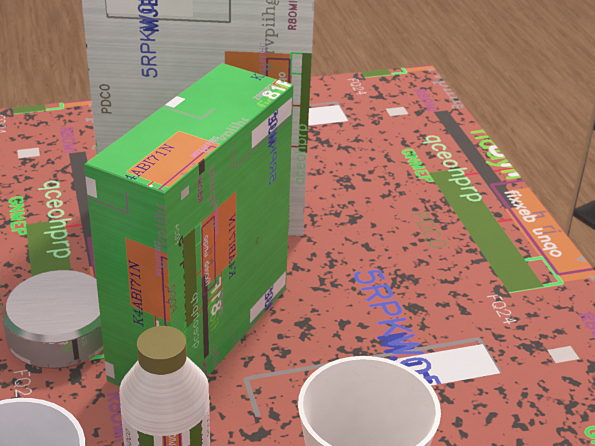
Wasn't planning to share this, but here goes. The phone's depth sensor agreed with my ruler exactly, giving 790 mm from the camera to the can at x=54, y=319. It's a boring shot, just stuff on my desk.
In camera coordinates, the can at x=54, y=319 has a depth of 790 mm.
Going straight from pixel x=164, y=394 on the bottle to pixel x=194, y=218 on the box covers 123 mm.
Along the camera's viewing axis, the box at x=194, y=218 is 694 mm out.
